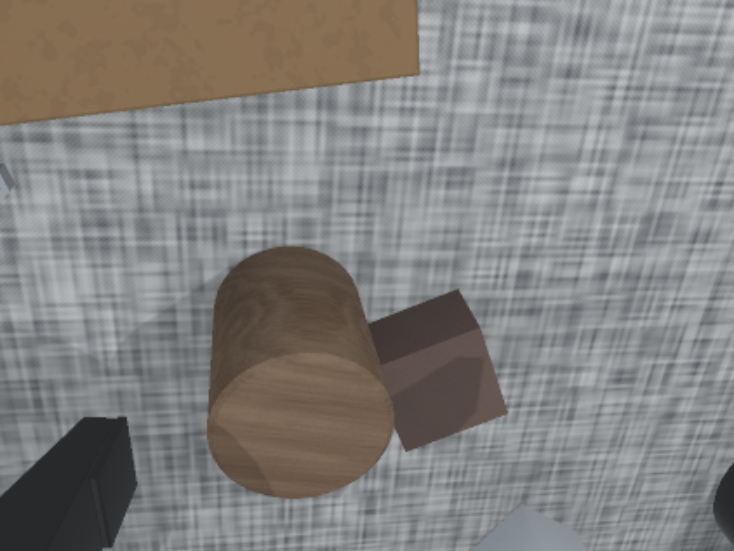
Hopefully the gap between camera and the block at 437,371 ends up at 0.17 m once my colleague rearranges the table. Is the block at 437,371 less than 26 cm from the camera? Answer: Yes
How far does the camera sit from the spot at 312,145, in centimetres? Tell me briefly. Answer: Roughly 17.5 cm from the viewpoint.
